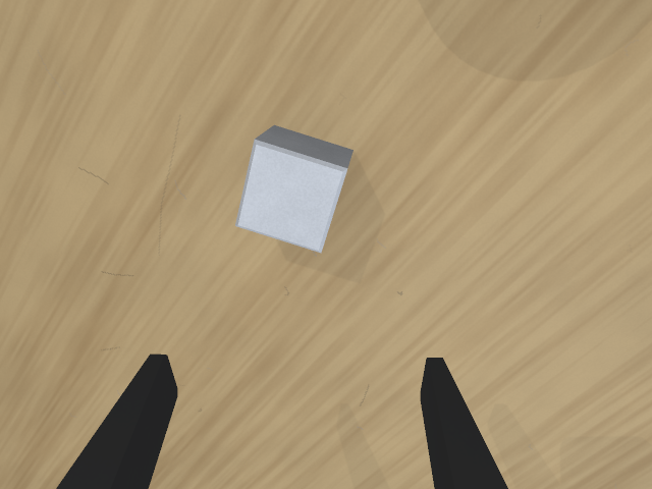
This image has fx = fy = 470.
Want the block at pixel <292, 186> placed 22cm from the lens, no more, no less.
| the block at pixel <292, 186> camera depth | 16cm |
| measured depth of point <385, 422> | 24cm |
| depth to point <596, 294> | 20cm |
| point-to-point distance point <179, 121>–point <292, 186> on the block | 7cm |
